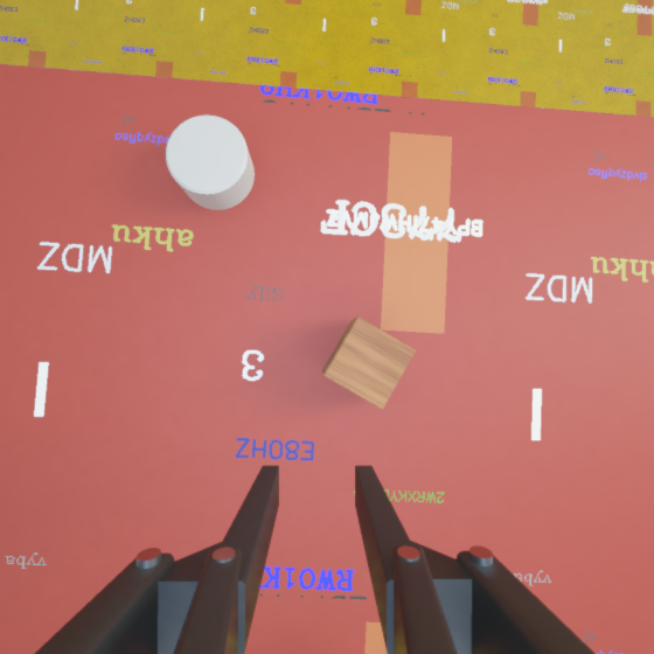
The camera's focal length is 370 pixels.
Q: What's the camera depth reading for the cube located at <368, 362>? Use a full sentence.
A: Seen from the camera, the cube located at <368, 362> lies at a depth of 0.194 m.
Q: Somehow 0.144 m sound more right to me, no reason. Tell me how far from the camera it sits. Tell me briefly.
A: The depth at the cube located at <368, 362> is 0.194 m.
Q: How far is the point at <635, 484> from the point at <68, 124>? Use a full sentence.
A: Measured in 3D, the distance from the point at <635, 484> to the point at <68, 124> is 0.422 m.
